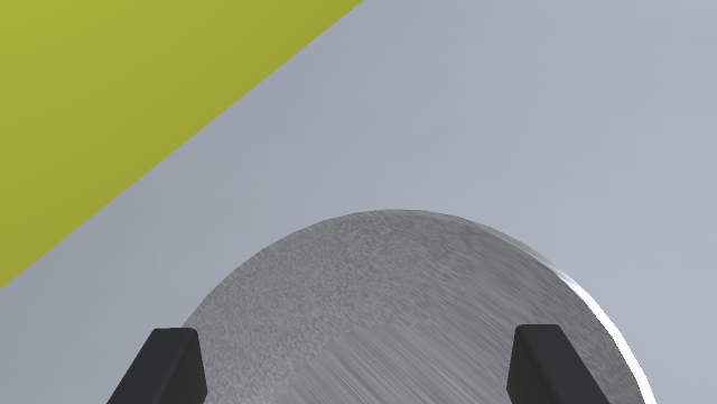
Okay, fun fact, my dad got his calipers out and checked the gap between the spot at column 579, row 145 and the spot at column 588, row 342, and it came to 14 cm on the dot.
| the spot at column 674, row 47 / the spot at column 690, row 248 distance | 16.6 cm. |
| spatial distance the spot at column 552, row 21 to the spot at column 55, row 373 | 39.7 cm. |
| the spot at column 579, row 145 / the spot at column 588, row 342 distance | 14 cm. |
